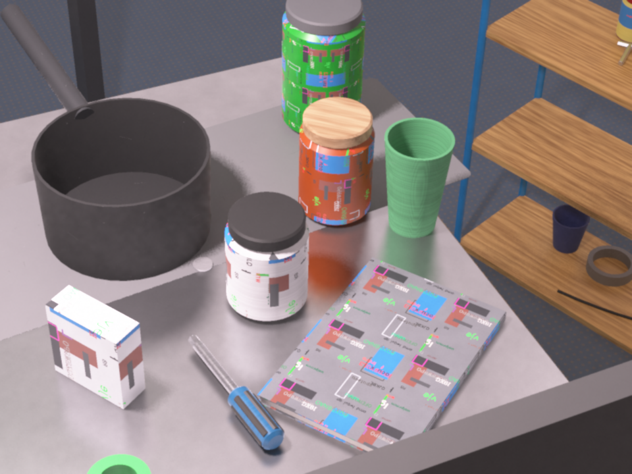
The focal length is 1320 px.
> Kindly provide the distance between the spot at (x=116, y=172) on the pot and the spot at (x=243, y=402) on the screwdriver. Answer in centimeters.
Around 36 cm.
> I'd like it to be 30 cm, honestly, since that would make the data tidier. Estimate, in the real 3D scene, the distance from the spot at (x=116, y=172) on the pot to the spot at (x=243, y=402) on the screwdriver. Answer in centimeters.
Around 36 cm.
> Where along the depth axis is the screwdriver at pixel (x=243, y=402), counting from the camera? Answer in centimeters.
Around 113 cm.
